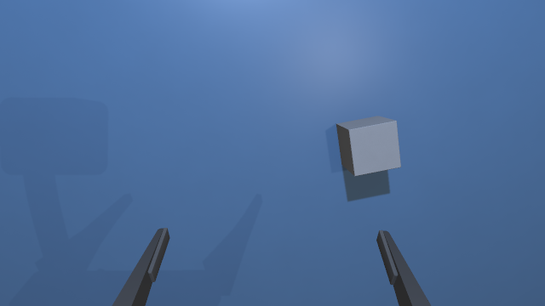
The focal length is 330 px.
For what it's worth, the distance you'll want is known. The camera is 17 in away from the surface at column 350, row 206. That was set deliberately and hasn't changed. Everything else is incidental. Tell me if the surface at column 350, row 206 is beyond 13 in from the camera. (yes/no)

yes

